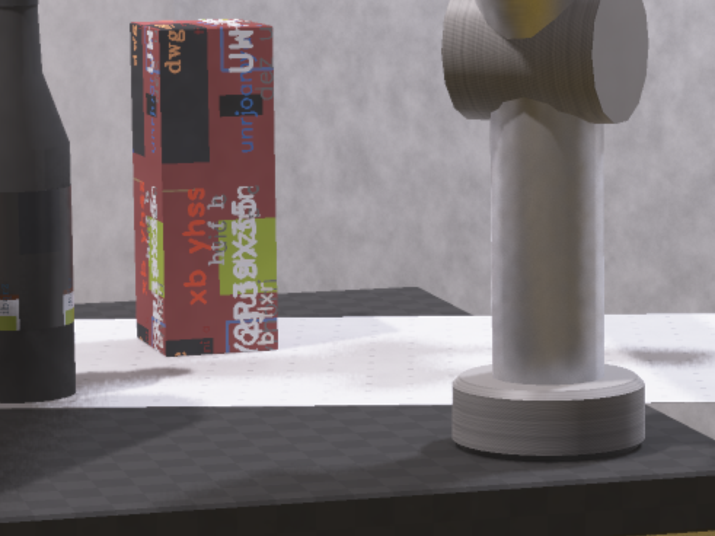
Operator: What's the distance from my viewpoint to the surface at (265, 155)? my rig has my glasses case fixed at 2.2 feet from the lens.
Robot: 6 feet.
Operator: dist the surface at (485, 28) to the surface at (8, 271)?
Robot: 1.1 feet
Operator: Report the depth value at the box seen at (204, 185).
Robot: I'd estimate 6 feet.
